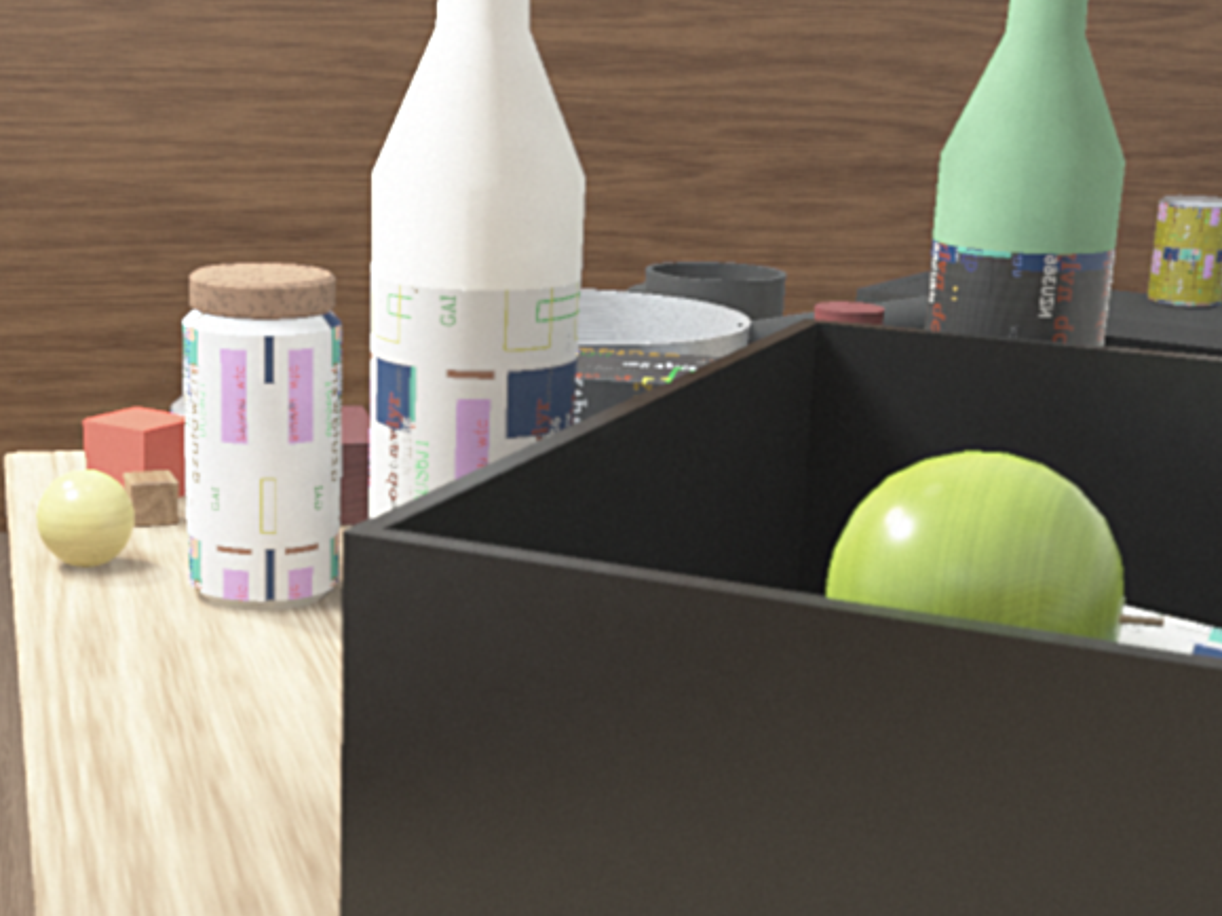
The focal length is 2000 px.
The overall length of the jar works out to 0.14 m.
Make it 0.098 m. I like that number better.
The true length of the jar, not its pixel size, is 0.14 m.
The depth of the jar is 0.806 m.
